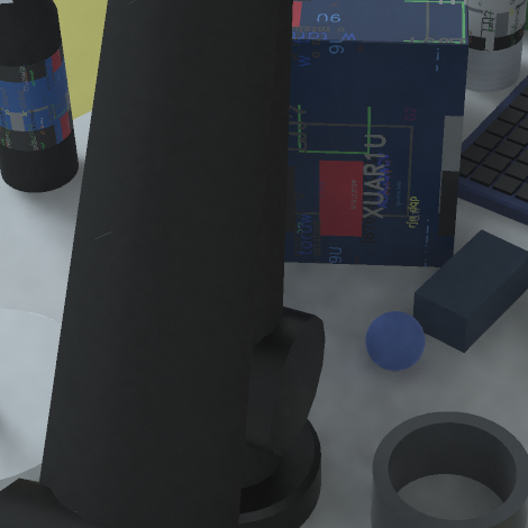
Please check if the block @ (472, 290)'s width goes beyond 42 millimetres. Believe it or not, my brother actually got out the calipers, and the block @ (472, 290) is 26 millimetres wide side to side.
no

